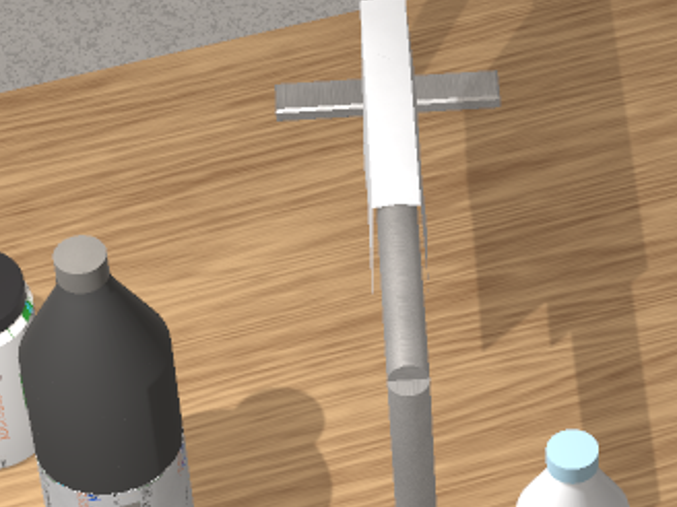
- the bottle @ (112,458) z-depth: 1.9 metres
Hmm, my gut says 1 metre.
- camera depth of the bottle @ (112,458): 1.9 metres
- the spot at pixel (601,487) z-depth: 1.9 metres
